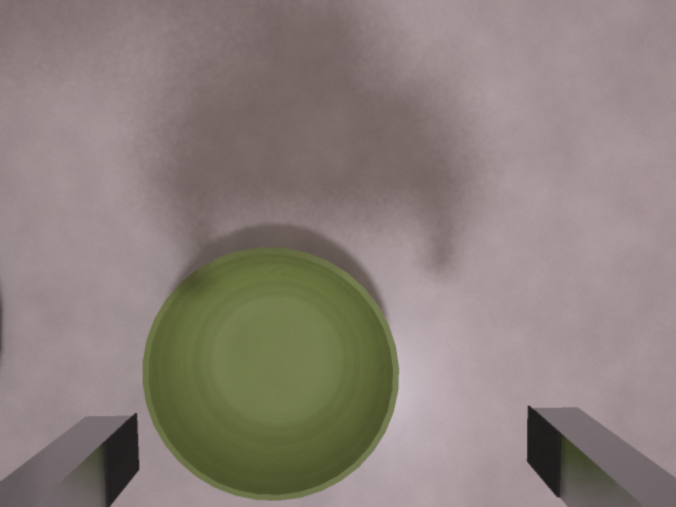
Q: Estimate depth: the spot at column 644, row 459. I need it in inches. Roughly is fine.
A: 4 inches
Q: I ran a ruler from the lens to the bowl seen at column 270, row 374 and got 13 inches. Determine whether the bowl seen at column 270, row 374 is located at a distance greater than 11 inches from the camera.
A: Yes
